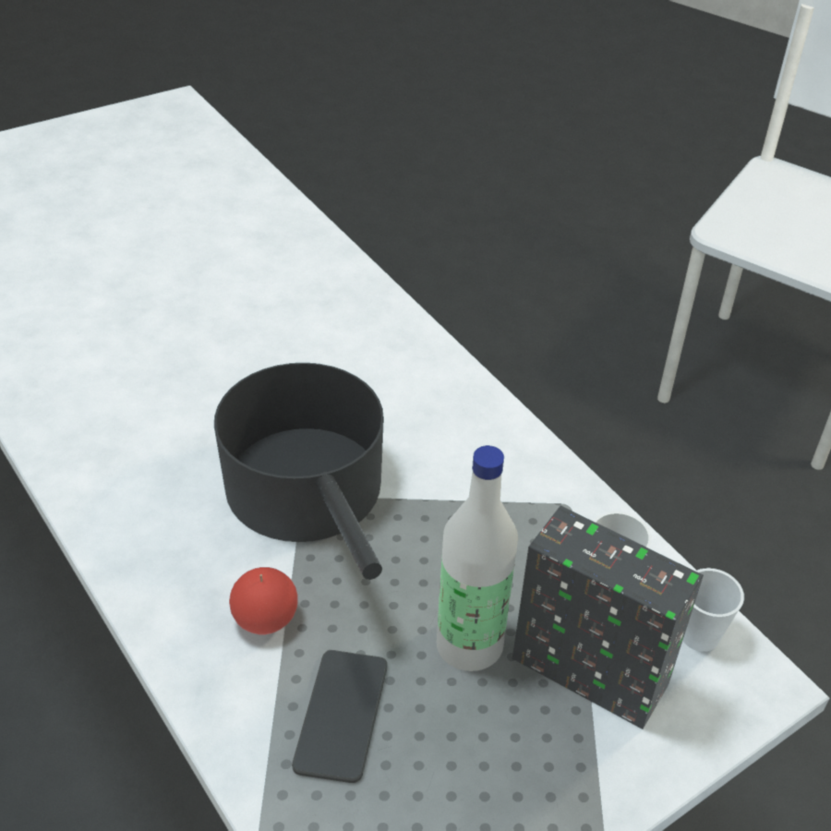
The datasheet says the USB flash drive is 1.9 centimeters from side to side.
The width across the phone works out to 7.2 centimeters.
